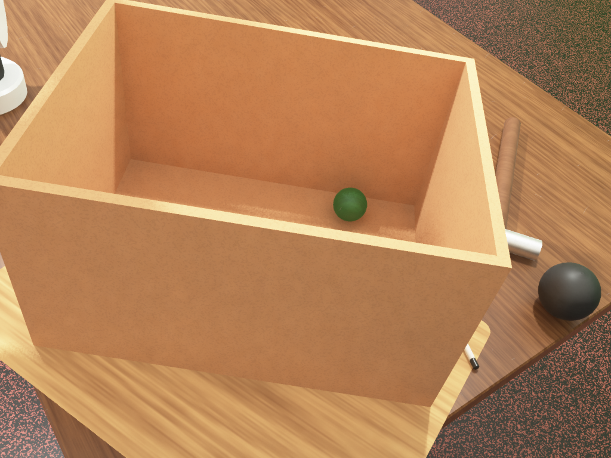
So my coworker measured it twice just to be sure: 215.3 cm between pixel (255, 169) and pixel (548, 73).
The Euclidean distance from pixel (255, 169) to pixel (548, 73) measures 215.3 cm.
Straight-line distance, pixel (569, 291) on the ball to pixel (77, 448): 52.4 cm.
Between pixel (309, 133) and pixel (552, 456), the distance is 104.7 cm.
